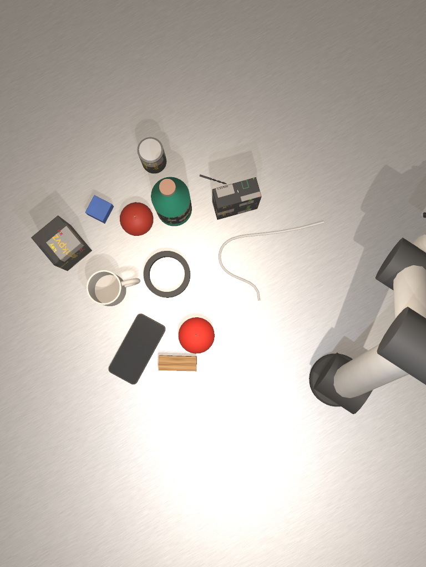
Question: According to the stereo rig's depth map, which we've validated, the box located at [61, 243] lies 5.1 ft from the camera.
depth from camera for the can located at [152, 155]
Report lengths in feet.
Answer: around 5.2 ft

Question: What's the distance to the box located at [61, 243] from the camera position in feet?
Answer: 5.1 ft

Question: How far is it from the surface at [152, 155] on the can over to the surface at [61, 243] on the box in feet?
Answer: around 0.7 ft

